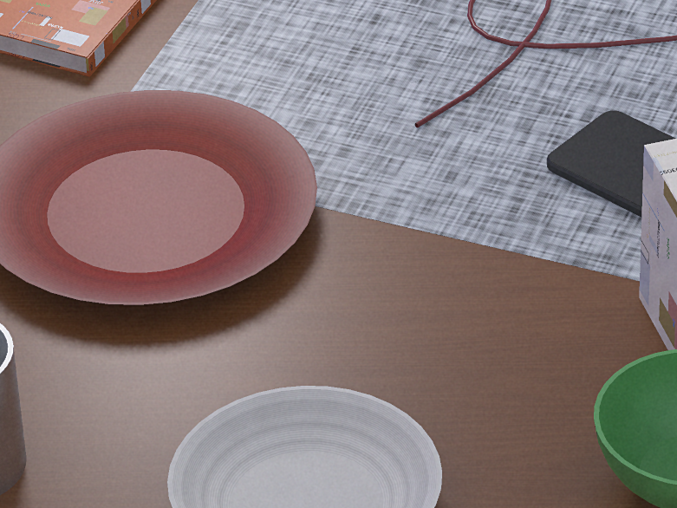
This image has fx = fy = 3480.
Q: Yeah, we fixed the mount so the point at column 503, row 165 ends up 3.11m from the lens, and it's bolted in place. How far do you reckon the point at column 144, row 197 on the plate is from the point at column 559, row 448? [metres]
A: 0.48m
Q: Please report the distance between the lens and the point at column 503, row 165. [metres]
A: 3.11m
